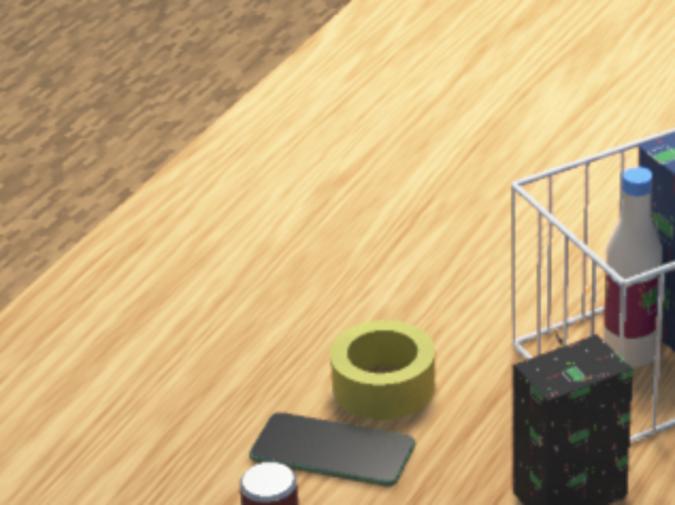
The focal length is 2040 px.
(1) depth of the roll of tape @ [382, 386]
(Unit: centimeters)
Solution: Roughly 213 centimeters.
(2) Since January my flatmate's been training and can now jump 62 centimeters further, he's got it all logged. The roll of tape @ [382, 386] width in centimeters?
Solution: Roughly 11 centimeters.
